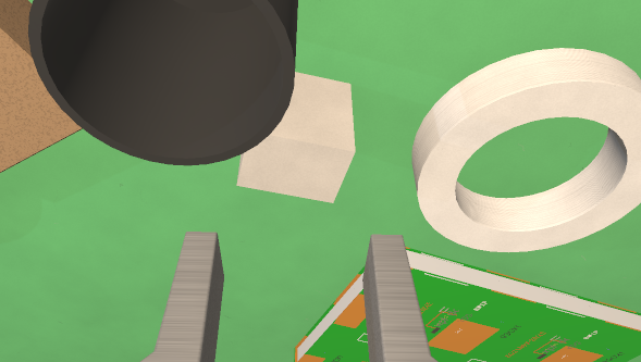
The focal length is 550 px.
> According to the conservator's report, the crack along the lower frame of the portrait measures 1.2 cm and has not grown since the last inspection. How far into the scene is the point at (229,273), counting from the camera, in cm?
36.1 cm.
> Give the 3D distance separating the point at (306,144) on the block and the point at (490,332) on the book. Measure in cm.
23.7 cm.
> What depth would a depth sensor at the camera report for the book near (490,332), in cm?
38.3 cm.
